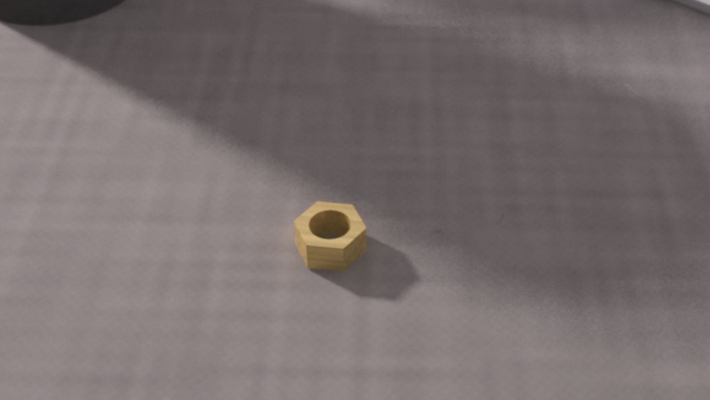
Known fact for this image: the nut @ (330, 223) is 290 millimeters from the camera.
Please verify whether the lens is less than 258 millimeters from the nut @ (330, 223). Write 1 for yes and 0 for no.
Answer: 0
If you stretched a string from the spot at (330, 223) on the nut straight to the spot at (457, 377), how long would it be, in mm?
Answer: roughly 59 millimeters
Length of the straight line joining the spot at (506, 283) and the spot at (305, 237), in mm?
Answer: roughly 54 millimeters
